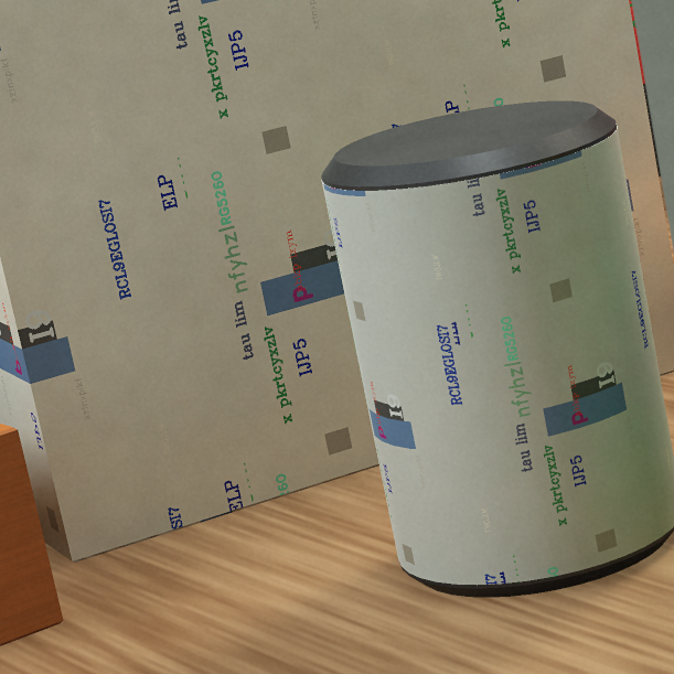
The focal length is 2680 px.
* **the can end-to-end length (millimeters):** 124
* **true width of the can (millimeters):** 72
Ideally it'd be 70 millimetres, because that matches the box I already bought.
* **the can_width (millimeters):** 72
